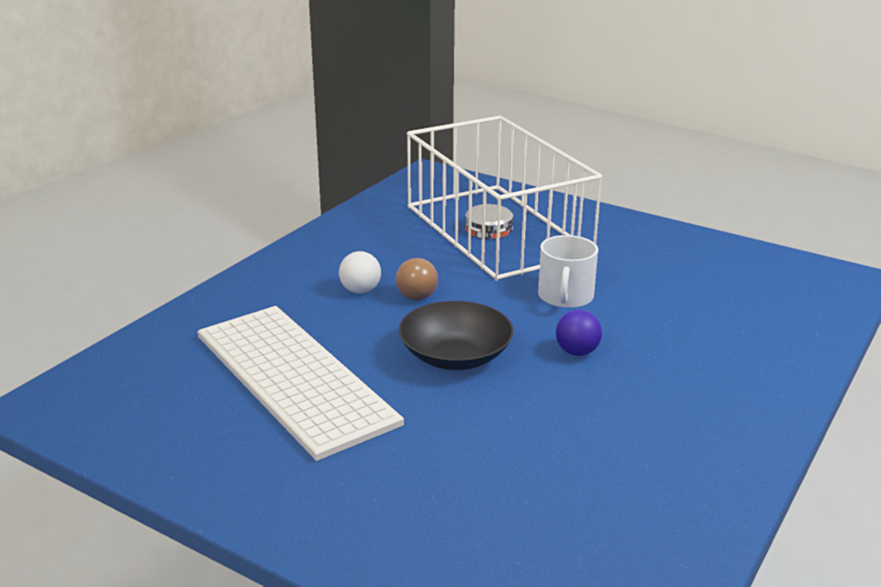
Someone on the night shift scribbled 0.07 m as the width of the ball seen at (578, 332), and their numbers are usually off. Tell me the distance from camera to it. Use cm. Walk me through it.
Real size ≈ 6.3 cm
Opposite edges: (556, 332), (601, 332)
Size in the image = 601 − 556 = 45 px
Focal length ≈ 1020 px
Depth = focal length × real size / size in the image = 1020 × 6.3 / 45 = 142.8 cm
